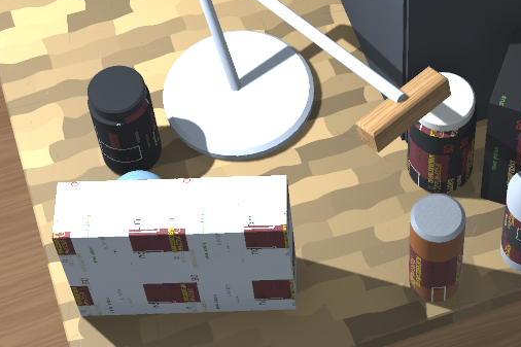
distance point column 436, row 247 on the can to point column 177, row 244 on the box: 24 centimeters.
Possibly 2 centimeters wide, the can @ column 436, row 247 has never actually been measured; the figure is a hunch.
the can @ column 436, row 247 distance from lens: 142 centimeters.
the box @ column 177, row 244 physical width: 22 centimeters.
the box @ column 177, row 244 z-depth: 140 centimeters.
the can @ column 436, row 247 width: 5 centimeters.
